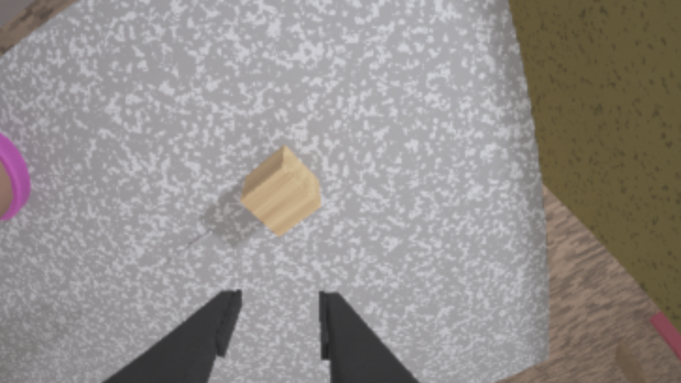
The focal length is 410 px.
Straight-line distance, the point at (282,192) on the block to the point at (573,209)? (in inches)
25.5 inches

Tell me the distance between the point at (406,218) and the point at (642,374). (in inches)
99.4 inches

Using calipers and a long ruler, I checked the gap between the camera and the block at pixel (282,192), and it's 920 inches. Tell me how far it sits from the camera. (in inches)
I think there's been a mix-up: it looks like 11.1 inches, not 920 inches.

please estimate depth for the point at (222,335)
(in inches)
4.1 inches

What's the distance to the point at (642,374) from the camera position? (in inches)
71.9 inches

